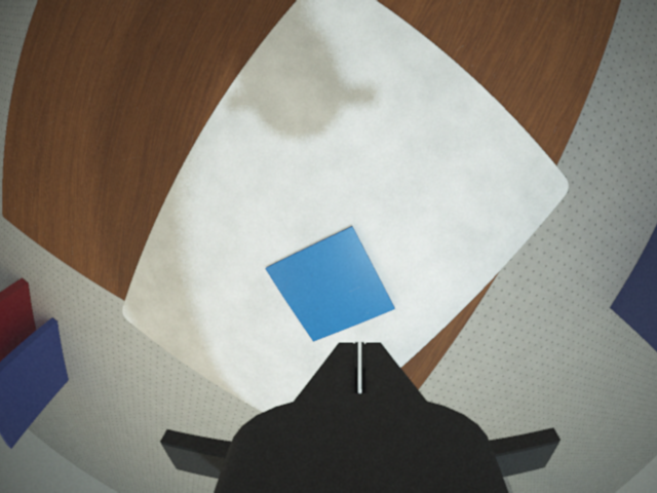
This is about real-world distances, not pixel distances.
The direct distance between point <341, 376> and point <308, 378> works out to 13.3 inches.
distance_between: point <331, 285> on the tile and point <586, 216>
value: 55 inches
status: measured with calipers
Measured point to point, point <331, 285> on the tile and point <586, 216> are 55 inches apart.
